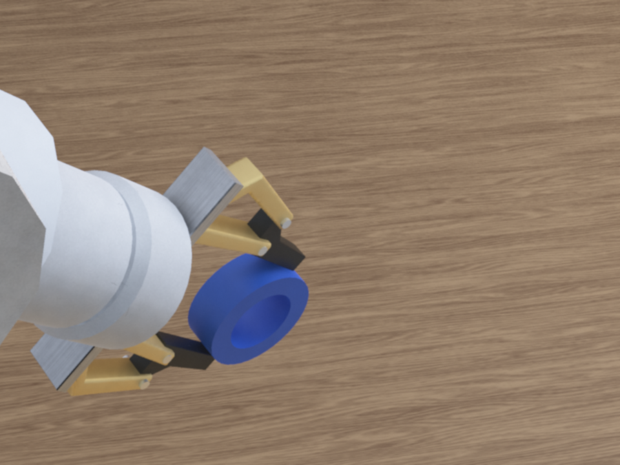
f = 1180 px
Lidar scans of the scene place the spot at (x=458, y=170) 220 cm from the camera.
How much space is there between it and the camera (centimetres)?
220 cm

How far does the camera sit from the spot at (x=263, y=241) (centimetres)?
54.7 cm

